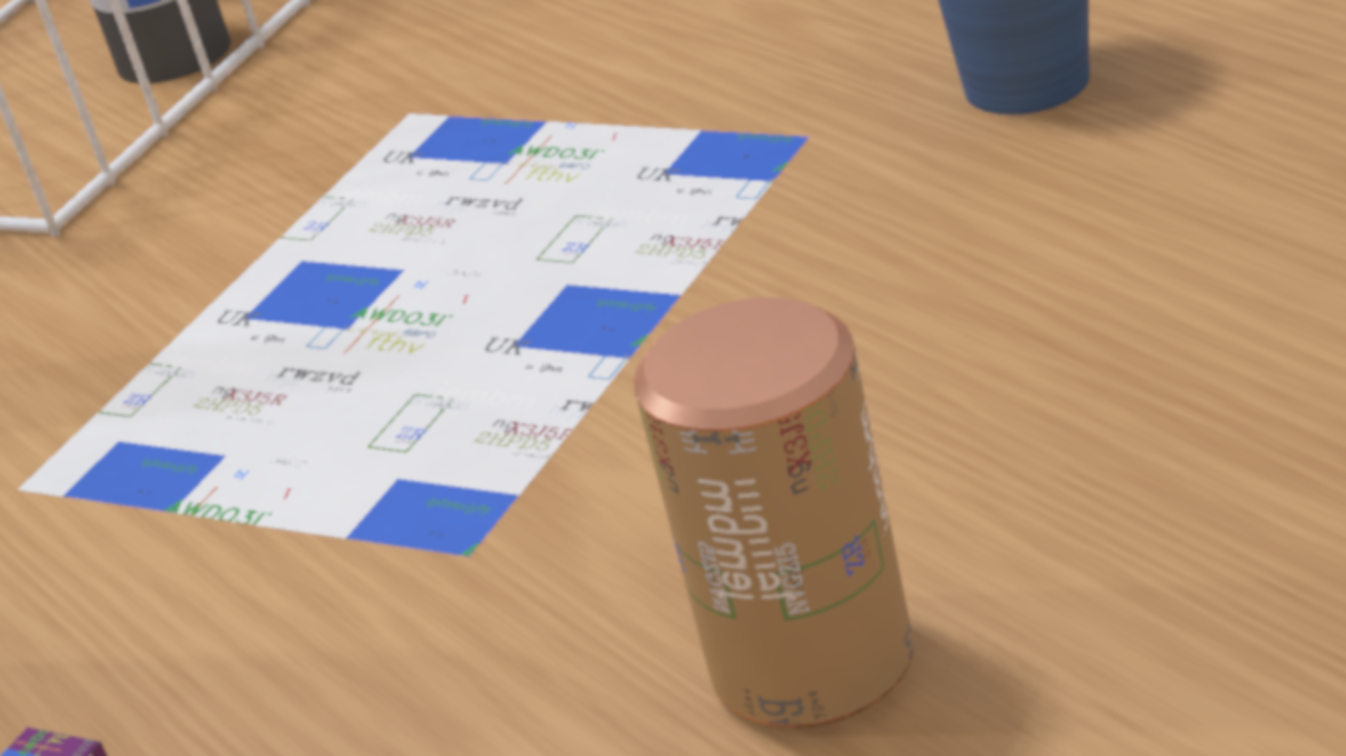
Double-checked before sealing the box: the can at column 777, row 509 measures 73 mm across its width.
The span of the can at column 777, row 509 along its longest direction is 152 mm.
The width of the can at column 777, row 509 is 73 mm.
